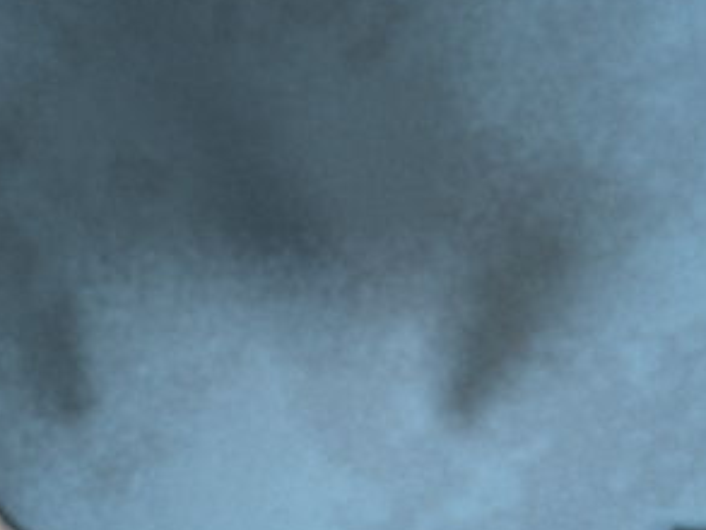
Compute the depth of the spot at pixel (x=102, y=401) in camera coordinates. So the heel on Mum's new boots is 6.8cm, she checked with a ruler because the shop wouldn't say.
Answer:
19.4cm
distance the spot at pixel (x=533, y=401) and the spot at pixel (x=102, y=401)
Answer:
9.6cm
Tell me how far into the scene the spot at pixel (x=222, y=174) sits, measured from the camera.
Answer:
17.6cm
